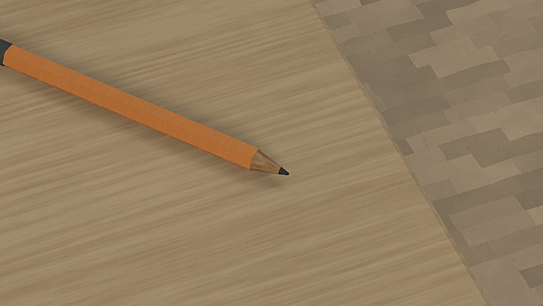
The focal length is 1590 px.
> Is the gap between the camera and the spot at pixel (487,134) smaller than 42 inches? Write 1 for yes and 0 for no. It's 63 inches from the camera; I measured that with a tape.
0
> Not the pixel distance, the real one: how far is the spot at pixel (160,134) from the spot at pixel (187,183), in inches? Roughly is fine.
1 inch
